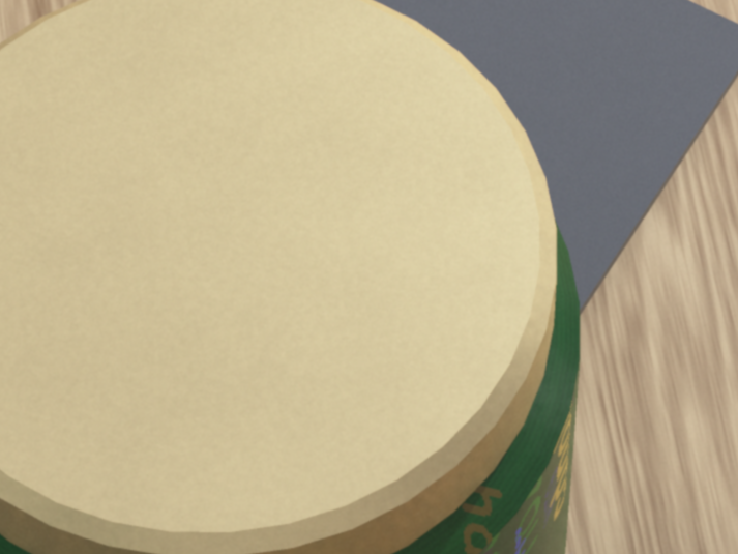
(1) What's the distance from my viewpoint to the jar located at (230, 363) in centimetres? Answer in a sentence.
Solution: The jar located at (230, 363) has a depth from the camera of 38.3 centimeters.
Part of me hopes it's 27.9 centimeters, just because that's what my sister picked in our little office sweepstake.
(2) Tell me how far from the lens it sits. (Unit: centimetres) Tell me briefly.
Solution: The depth of the jar located at (230, 363) is 38.3 centimeters.
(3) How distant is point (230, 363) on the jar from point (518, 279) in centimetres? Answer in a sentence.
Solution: Taking depth into account, point (230, 363) on the jar and point (518, 279) are 3.4 centimeters apart.
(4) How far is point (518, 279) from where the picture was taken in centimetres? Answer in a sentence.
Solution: Relative to the camera, point (518, 279) sits at a depth of 38.8 centimeters.
